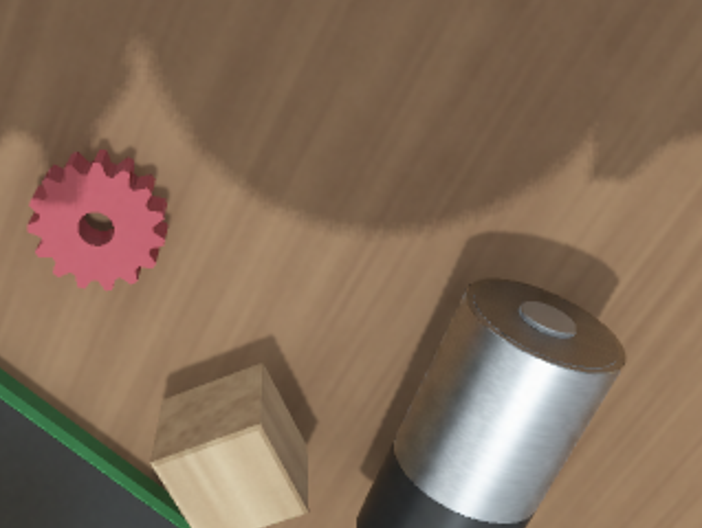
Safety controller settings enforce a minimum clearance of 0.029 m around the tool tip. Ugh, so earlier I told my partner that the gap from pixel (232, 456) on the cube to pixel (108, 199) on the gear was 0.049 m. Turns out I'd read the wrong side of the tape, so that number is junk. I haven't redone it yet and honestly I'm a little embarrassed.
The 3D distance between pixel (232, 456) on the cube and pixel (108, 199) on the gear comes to 0.057 m.
